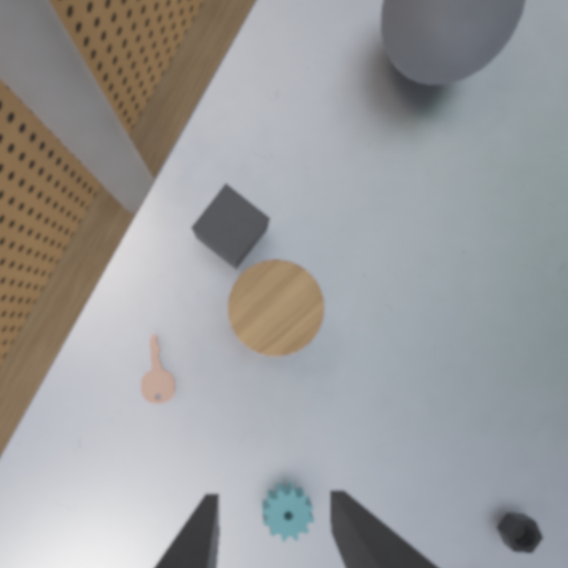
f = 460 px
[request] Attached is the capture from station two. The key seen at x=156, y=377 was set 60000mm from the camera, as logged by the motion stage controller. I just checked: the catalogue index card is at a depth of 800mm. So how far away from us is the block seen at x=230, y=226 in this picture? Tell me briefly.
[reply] 245mm or so.
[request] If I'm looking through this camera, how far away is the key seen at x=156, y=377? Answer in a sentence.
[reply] About 259mm, going by the photo. Is 60000mm a typo?
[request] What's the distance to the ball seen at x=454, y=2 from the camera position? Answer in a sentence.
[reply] That's 232mm.
